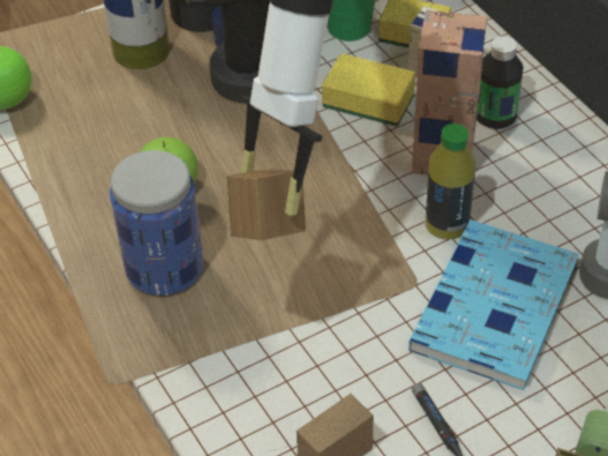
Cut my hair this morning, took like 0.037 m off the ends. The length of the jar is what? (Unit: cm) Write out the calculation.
Distance ≈ 140.7 cm
Opposite edges: (144, 151), (172, 294)
Span in the image = sqrt((172 - 144)^2 + (294 - 151)^2) = 146 px
Focal length ≈ 1290 px
Real span = distance * span in the image / focal length = 140.7 * 146 / 1290 = 15.9 cm
